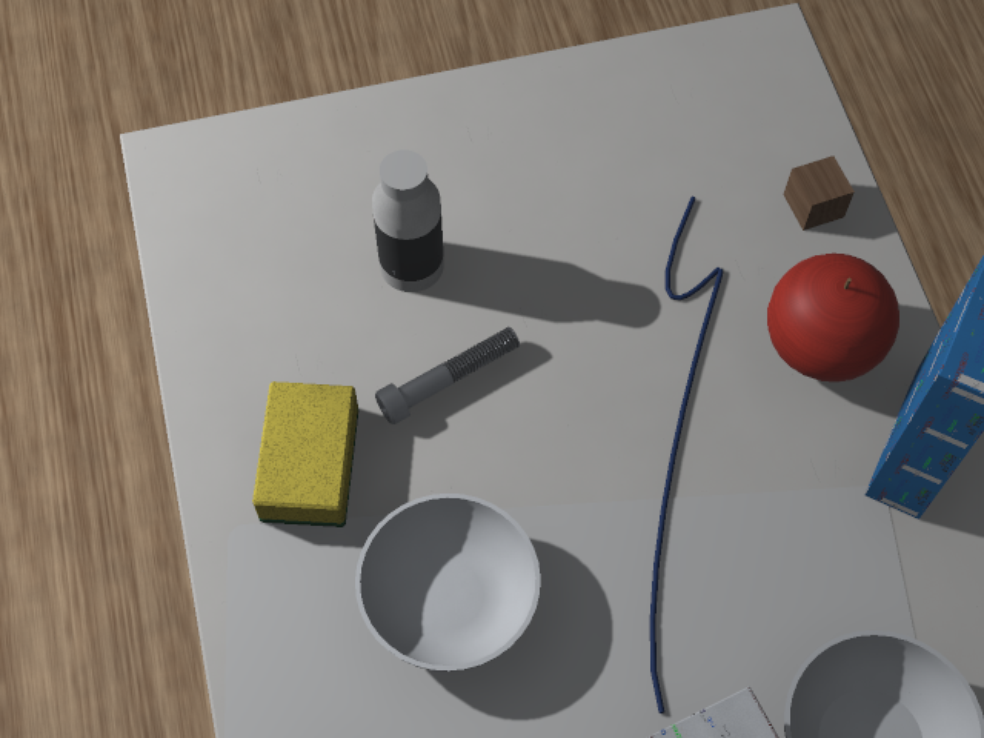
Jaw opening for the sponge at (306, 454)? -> 5.9 centimetres
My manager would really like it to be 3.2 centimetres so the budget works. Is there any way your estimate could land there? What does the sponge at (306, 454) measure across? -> 5.9 centimetres
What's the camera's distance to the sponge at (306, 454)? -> 91.1 centimetres
